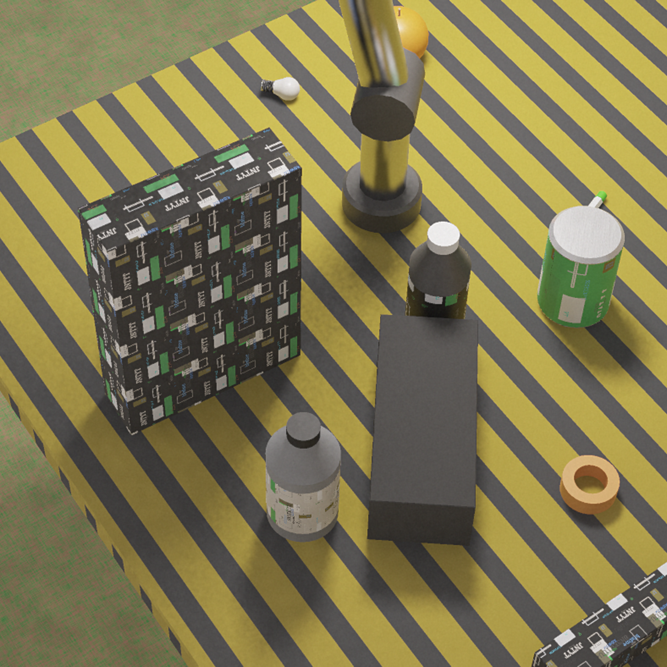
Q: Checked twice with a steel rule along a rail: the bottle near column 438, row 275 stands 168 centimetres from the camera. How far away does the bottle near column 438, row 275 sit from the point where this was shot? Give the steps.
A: Distance ≈ 168.0 cm (from the question)
So the depth is 168.0 cm.
